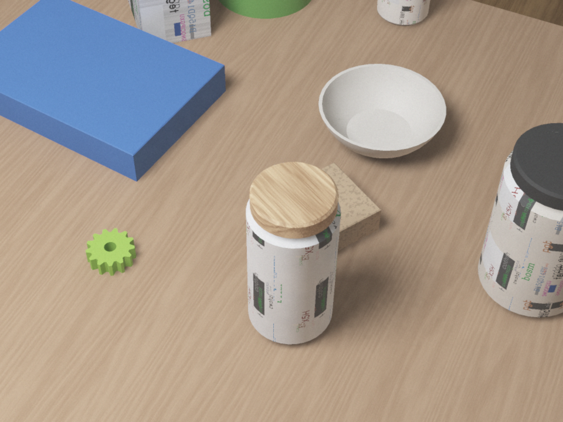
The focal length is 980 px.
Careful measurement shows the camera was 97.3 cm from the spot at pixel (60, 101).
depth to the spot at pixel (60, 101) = 97.3 cm.
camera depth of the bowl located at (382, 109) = 101.9 cm.
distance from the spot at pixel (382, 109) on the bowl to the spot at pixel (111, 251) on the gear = 32.6 cm.
